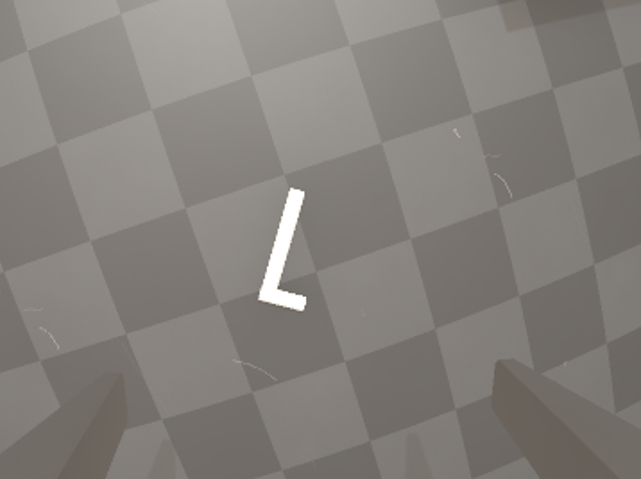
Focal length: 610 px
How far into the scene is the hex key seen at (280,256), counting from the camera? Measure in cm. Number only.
23.5

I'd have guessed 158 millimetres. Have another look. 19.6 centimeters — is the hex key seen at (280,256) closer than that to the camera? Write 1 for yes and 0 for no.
0

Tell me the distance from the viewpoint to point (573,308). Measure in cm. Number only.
26.3

